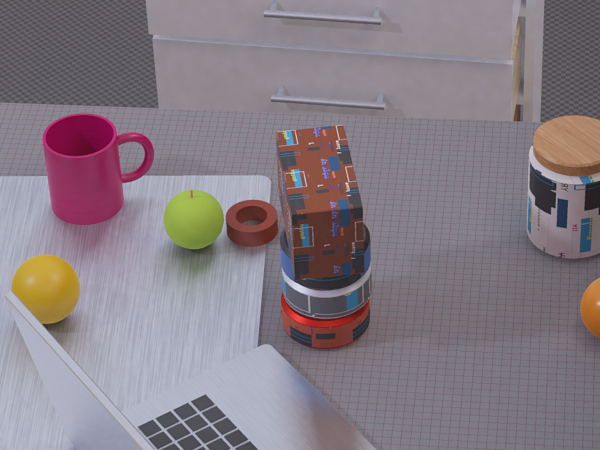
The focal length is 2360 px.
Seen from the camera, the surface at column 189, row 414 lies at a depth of 7.1 feet.
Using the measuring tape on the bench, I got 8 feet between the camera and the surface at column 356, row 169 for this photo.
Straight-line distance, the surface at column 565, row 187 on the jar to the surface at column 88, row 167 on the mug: 1.5 feet.
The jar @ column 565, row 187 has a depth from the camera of 7.4 feet.
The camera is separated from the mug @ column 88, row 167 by 7.7 feet.
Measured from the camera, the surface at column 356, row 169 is 8 feet away.
